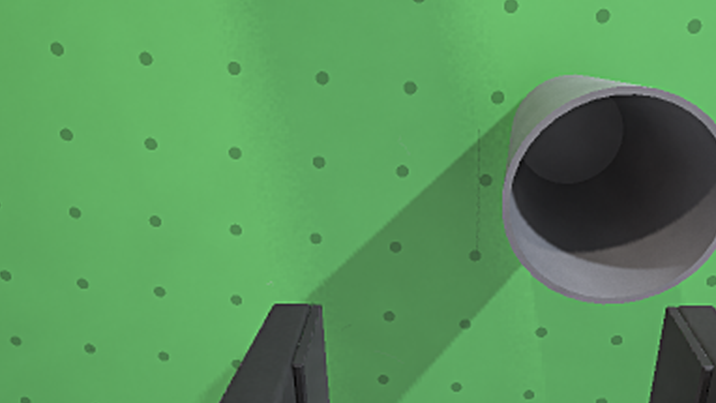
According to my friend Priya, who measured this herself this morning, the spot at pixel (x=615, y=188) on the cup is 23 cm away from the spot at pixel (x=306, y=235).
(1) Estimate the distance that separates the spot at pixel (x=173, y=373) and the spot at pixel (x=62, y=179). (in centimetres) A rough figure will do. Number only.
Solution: 18
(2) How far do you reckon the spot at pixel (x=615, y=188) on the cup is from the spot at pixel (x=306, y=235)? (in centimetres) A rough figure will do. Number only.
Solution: 23
